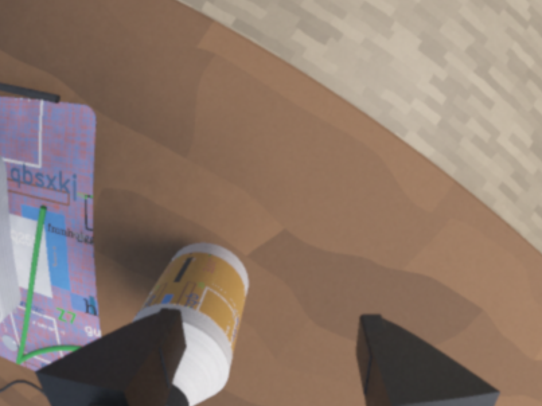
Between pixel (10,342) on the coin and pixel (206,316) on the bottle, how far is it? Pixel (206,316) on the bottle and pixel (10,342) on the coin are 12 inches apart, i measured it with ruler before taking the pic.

12 inches.

